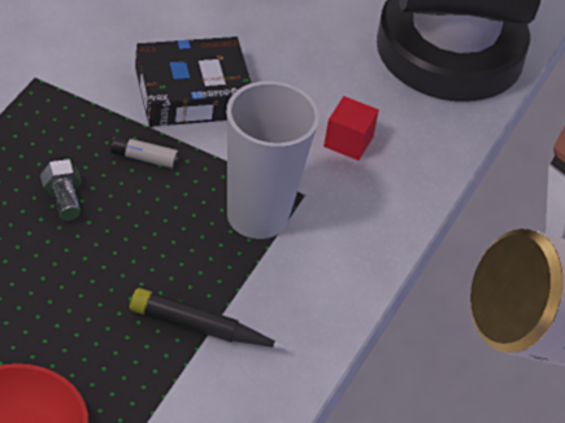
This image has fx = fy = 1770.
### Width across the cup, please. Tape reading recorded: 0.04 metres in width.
Using the given value, 0.04 metres.

